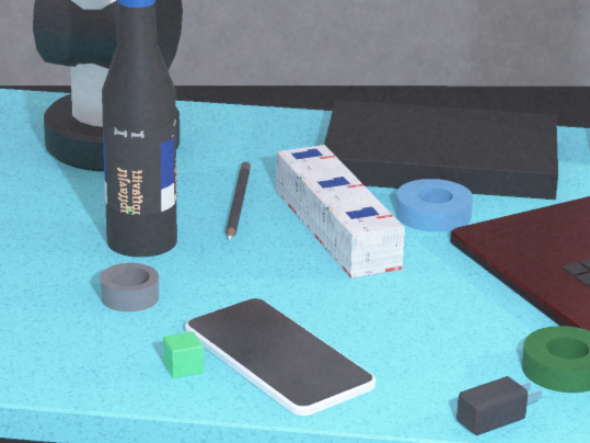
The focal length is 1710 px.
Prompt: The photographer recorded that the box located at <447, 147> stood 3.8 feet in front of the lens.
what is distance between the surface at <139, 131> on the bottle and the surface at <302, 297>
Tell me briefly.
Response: I get 0.4 feet.

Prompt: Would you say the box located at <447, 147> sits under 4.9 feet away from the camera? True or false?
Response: true

